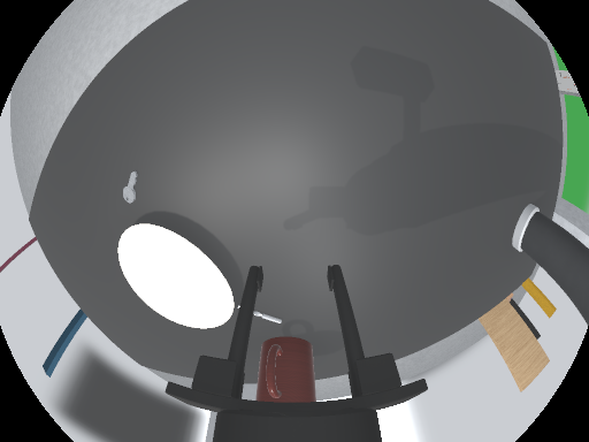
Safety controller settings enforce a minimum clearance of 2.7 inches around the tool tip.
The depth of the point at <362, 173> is 5.9 inches.
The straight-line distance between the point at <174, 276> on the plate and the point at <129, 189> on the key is 4.4 inches.
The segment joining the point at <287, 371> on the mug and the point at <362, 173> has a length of 9.6 inches.
